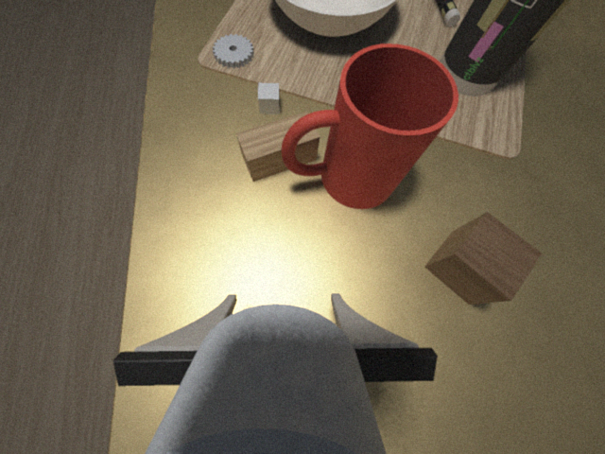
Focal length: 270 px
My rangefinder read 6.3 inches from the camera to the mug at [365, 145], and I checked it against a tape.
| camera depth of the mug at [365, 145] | 6.3 inches |
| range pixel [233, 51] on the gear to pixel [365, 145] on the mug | 8.5 inches |
